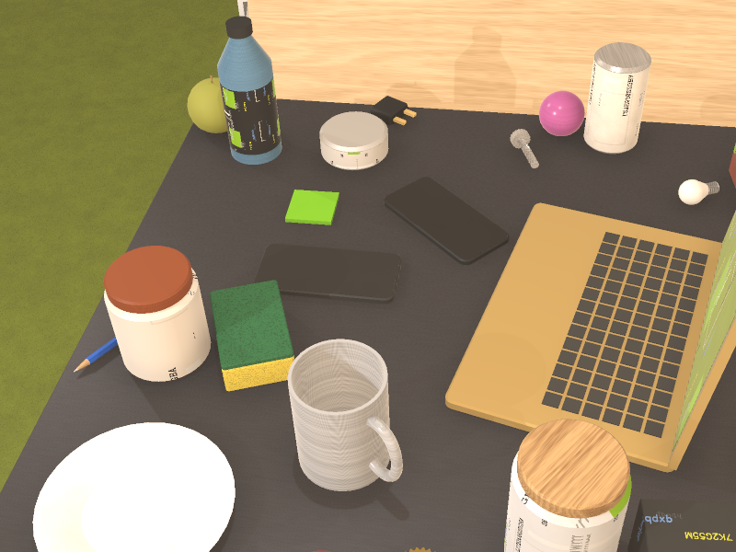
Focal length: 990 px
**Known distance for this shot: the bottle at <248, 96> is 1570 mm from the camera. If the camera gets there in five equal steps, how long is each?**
314 mm

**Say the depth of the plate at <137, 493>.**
roughly 1182 mm

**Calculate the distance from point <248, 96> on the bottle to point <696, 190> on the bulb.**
roughly 710 mm

